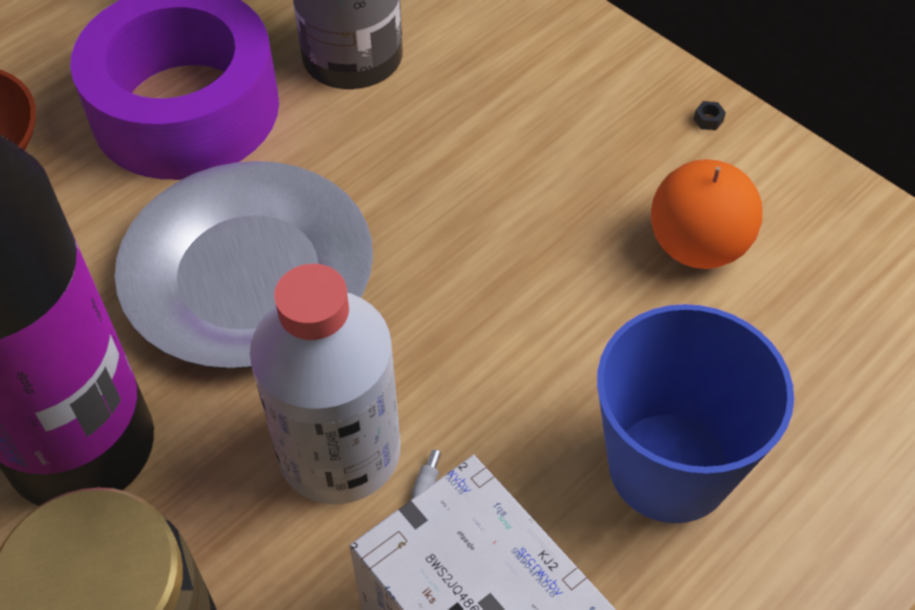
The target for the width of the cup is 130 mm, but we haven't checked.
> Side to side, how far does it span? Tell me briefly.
Something like 99 mm.
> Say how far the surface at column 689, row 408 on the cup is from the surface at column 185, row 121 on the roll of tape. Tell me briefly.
roughly 318 mm
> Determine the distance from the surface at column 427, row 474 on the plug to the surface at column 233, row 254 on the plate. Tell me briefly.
Looks like 178 mm.
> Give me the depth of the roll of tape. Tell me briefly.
Its depth is about 677 mm.
